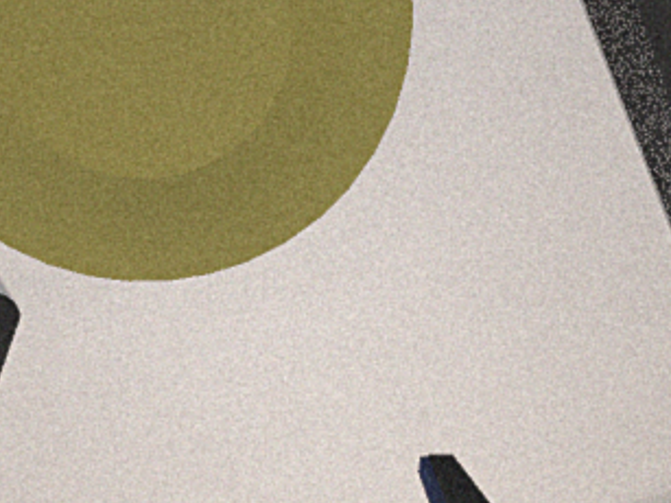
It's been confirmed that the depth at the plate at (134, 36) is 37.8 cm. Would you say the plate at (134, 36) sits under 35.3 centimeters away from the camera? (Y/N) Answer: N
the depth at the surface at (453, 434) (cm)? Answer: approximately 56.5 centimeters
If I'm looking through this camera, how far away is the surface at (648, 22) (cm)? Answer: approximately 141.2 centimeters
